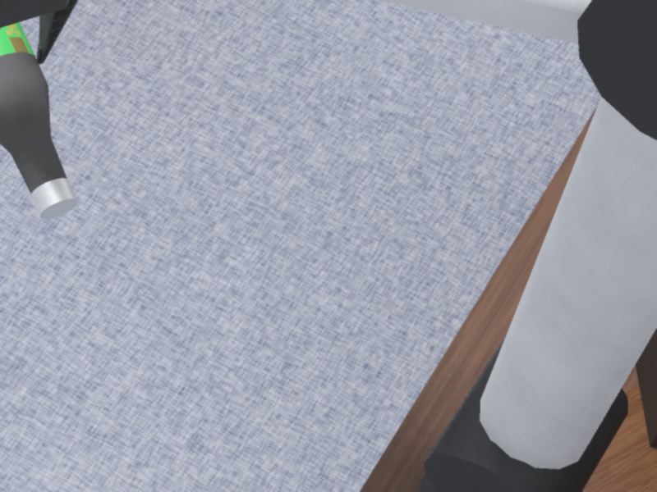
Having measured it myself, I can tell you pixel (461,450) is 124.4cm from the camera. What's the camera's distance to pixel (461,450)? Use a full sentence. The camera sees pixel (461,450) at a depth of 124.4cm.
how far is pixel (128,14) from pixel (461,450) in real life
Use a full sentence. In the real scene, pixel (461,450) and pixel (128,14) are separated by 163.7cm, point to point.
